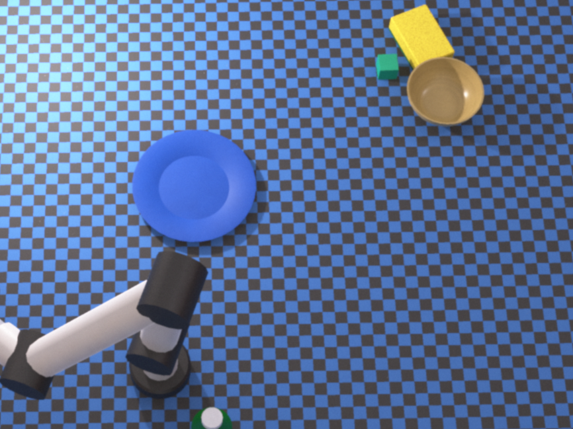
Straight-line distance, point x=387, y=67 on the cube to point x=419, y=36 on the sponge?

0.3 ft

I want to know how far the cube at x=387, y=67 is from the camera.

7.8 ft

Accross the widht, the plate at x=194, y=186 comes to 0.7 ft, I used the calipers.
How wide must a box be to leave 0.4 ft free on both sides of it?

1.5 ft

